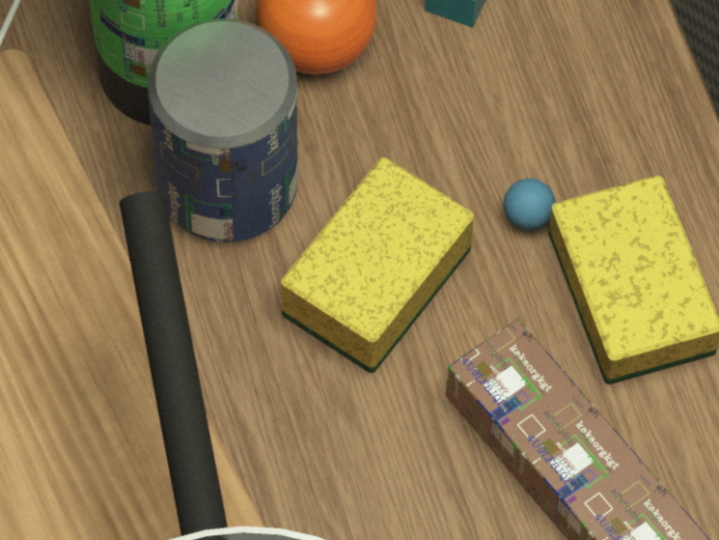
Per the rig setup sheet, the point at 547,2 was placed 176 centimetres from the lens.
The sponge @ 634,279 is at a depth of 165 centimetres.
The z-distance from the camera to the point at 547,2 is 176 centimetres.
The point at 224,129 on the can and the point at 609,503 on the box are 25 centimetres apart.
